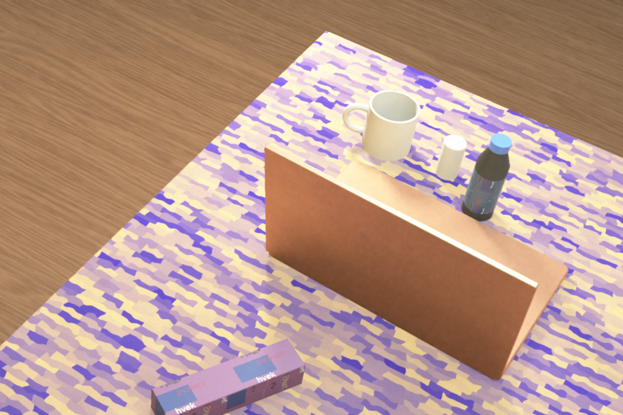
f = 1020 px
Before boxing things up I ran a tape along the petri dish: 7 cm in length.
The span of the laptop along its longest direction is 41 cm.
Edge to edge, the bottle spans 5 cm.
